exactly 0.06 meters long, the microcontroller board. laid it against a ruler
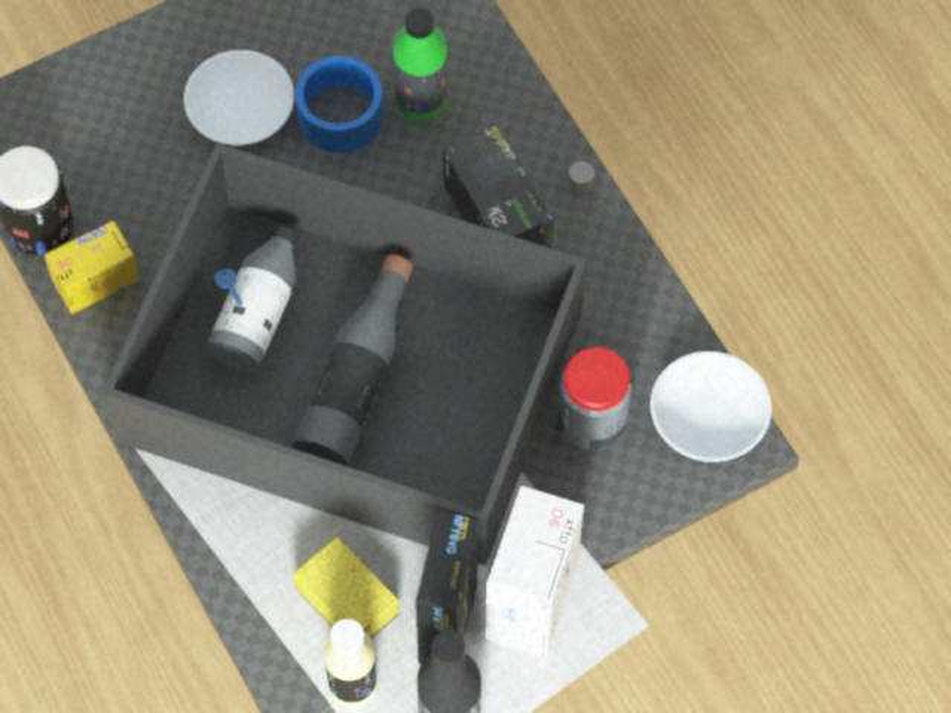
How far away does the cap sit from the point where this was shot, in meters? Roughly 2.85 meters.
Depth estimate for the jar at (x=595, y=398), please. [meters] That's 2.64 meters.
